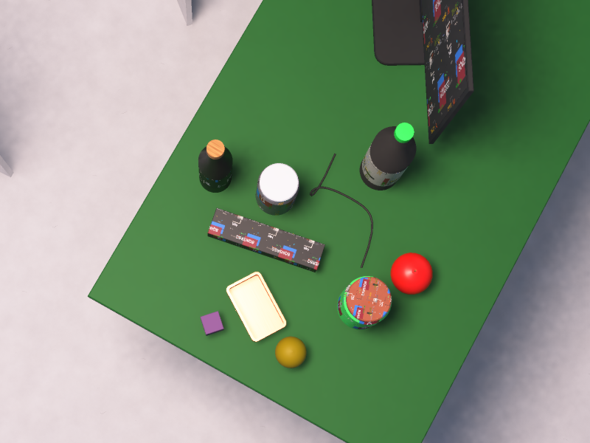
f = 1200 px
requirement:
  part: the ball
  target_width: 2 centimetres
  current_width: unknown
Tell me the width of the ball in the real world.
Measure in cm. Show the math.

Depth ≈ 212.8 cm
Opposite edges: (275, 352), (306, 352)
Span in pixels = 306 - 275 = 31 px
Actual span = depth * span in pixels / focal length = 212.8 * 31 / 1200 = 5.5 cm
